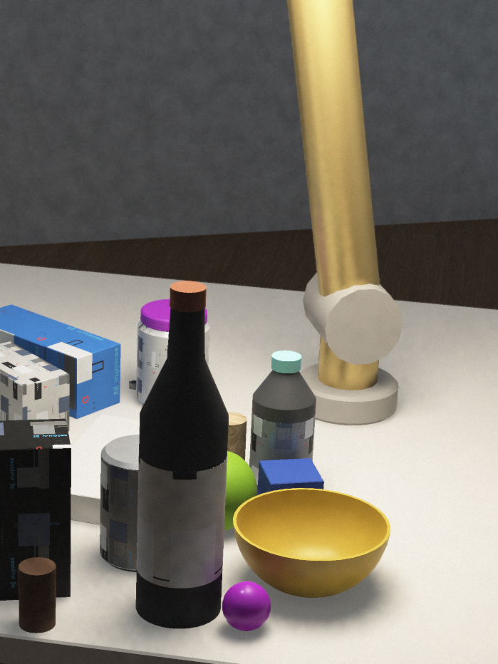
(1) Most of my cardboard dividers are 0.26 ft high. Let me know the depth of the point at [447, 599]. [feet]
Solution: approximately 5 ft
